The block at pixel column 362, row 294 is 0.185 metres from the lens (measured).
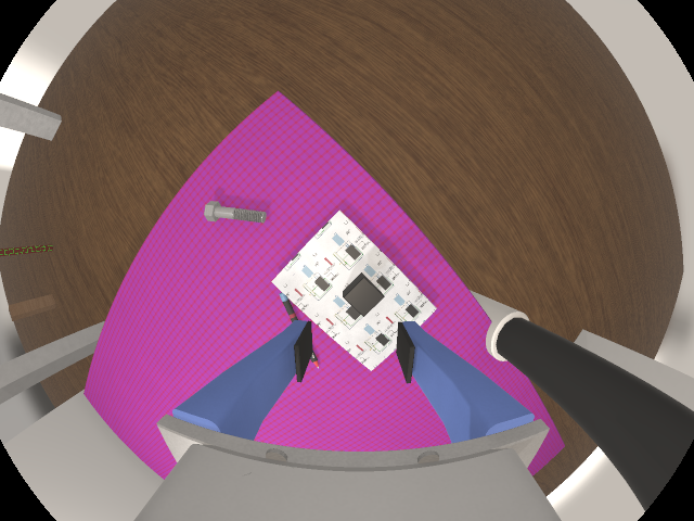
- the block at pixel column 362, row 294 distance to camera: 0.185 metres
